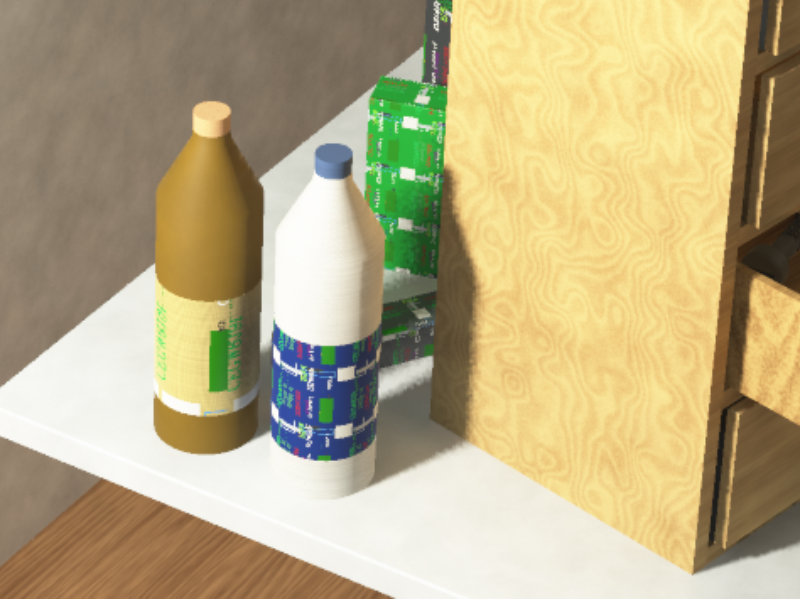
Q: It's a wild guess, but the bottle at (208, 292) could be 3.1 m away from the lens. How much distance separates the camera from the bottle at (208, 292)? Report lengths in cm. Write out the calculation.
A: True size ≈ 8.5 cm
Edge pixels: (155, 276), (260, 279)
Apparent size = √((260 − 155)² + (279 − 276)²) = 105 px
Focal length ≈ 3820 px
Depth = focal length × true size ÷ apparent size = 3820 × 8.5 ÷ 105 = 309.2 cm
